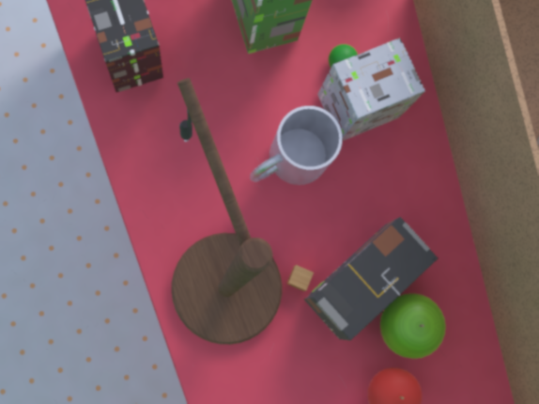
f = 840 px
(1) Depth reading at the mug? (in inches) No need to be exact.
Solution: 40 in from the camera.
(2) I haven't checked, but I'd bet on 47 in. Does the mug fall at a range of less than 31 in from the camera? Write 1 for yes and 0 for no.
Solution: 0
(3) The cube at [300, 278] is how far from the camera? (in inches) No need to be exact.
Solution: 38 in.
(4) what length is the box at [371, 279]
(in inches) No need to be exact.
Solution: 6 in, roughly.
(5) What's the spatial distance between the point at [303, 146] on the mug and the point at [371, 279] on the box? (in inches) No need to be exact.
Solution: Close to 7 in.
